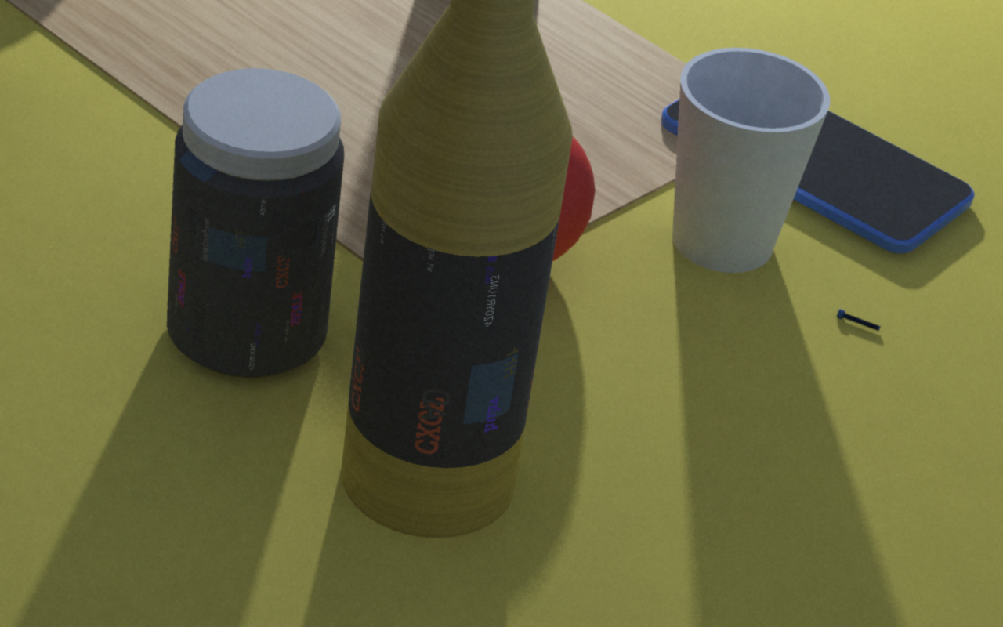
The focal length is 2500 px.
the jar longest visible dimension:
0.14 m
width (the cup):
0.06 m
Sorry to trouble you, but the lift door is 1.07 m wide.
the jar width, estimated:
0.07 m
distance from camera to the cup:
1.18 m
